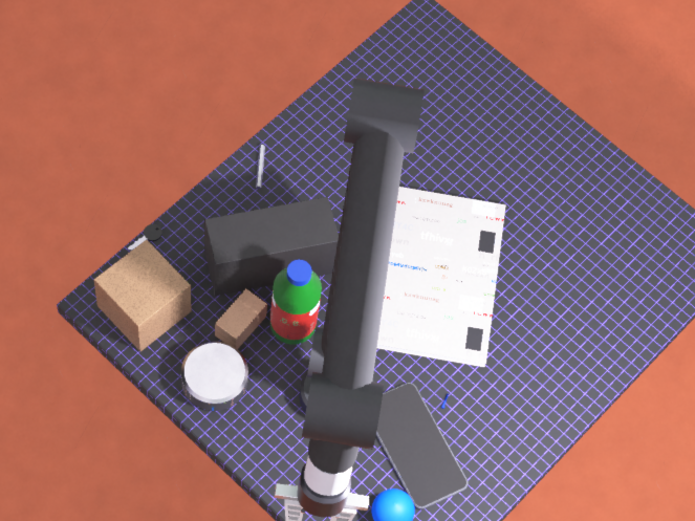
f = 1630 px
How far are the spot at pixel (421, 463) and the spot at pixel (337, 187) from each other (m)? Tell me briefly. approx 0.41 metres
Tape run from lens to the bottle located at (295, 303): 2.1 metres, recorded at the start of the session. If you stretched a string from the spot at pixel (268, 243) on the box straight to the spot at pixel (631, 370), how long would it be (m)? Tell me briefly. 0.53 metres
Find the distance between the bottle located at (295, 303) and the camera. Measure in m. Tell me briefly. It's 2.1 metres, as stated.
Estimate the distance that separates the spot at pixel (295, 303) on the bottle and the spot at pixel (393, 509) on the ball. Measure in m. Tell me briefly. Straight line: 0.29 metres.
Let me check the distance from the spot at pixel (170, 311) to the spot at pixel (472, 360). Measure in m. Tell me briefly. 0.41 metres
